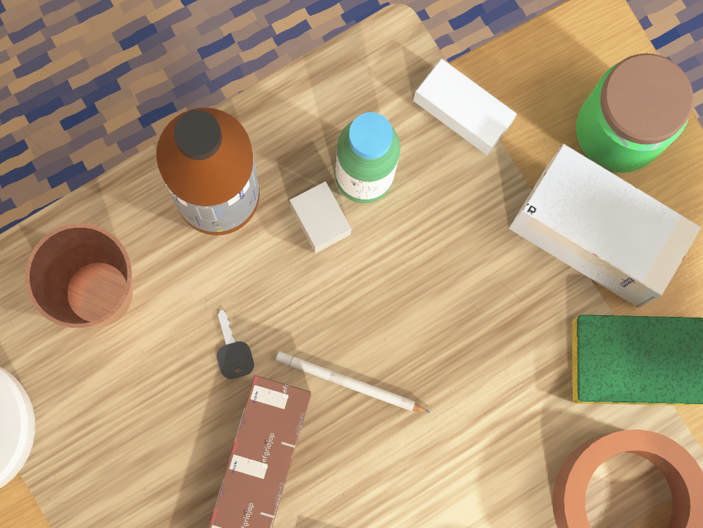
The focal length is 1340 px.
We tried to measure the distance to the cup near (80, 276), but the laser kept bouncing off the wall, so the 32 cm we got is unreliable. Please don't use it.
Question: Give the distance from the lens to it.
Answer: Looks like 102.2 cm.

